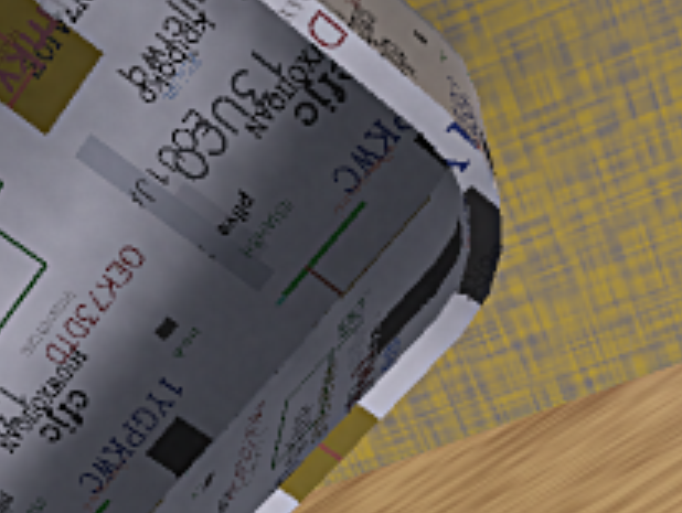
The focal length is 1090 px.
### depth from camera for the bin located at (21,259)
around 24.5 cm

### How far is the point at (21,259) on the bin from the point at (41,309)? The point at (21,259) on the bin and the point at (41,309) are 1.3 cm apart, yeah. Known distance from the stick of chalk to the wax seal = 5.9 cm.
1.3 cm

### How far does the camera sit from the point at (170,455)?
around 27.7 cm

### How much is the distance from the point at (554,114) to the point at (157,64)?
around 8.7 cm

